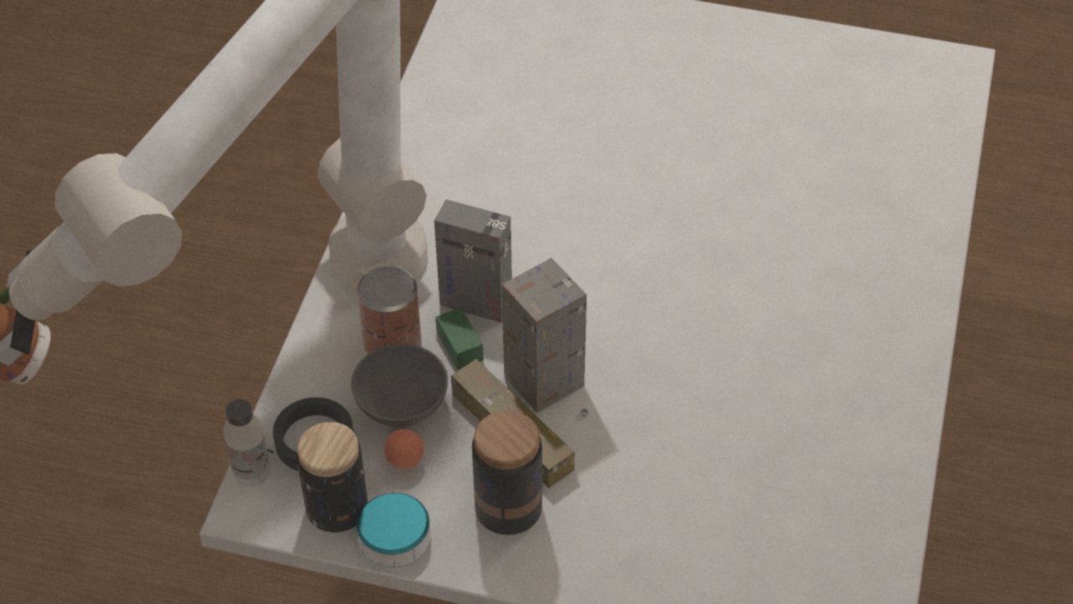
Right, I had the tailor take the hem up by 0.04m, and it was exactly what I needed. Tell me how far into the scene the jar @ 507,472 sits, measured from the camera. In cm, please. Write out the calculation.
Real span ≈ 7.8 cm
Edges: (473, 473), (541, 473)
Apparent span = 541 − 473 = 68 px
Focal length ≈ 1820 px
Distance from the camera = focal length × real span ÷ apparent span = 1820 × 7.8 ÷ 68 = 208.8 cm
